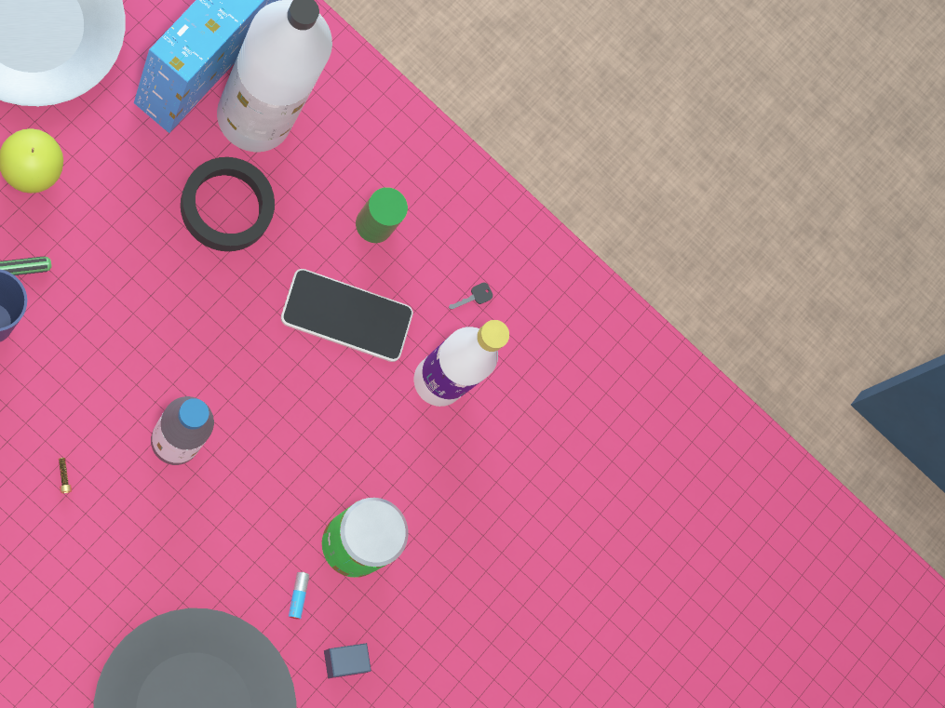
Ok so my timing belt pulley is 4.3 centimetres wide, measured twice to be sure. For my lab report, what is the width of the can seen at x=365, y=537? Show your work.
Depth ≈ 205.0 cm
Opposite edges: (346, 510), (383, 565)
Apparent size = sqrt((383 - 346)^2 + (565 - 510)^2) = 66 px
Focal length ≈ 1940 px
Real size = depth * apparent size / focal length = 205.0 * 66 / 1940 = 7.0 cm
